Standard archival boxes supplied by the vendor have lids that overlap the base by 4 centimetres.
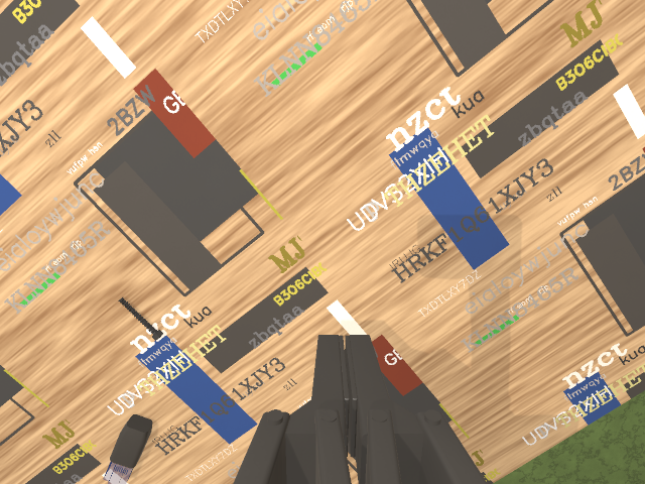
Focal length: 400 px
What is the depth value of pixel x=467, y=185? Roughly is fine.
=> In camera coordinates, pixel x=467, y=185 has a depth of 18 centimetres.
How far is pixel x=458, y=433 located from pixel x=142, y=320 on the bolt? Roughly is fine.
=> Pixel x=142, y=320 on the bolt and pixel x=458, y=433 are 17 centimetres apart.
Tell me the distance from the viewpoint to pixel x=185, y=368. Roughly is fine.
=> Pixel x=185, y=368 sits 20 centimetres from the camera.
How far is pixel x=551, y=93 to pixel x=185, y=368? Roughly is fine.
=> The 3D distance between pixel x=551, y=93 and pixel x=185, y=368 comes to 21 centimetres.
